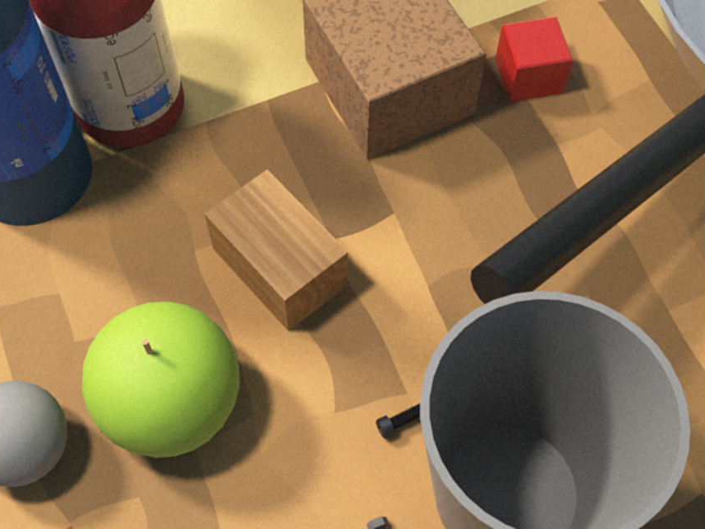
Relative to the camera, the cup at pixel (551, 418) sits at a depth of 41.5 cm.
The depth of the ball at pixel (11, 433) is 39.1 cm.
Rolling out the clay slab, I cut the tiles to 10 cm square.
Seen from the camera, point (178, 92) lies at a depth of 49.8 cm.
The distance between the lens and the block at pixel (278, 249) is 43.8 cm.
